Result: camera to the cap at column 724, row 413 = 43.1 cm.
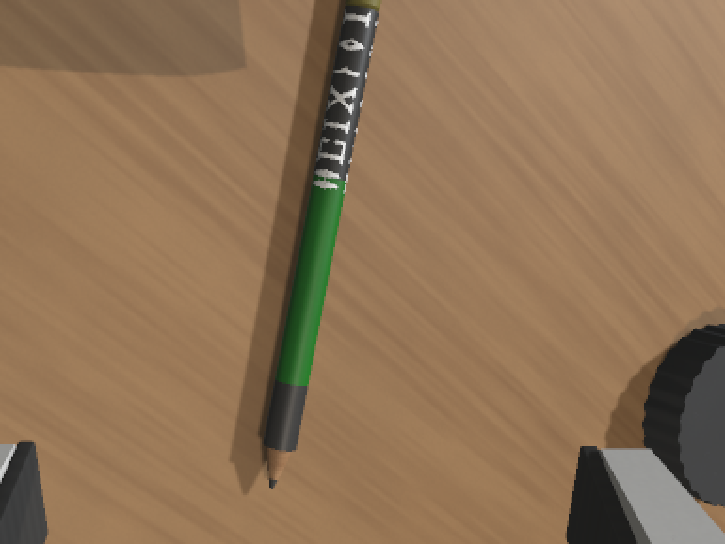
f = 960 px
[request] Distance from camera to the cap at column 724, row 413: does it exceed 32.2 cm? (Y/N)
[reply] Y
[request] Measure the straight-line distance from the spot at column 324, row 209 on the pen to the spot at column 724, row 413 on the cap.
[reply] 21.6 cm
